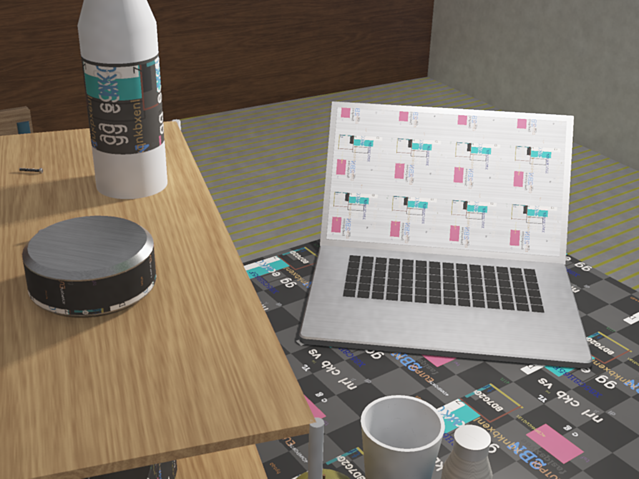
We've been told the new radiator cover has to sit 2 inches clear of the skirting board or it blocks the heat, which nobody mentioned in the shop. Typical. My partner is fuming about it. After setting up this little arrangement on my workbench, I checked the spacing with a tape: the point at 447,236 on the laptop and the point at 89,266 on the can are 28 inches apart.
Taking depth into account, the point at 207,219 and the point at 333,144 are 22.1 inches apart.
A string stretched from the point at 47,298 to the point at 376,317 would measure 21.6 inches.
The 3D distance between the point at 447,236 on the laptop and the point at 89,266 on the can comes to 28 inches.
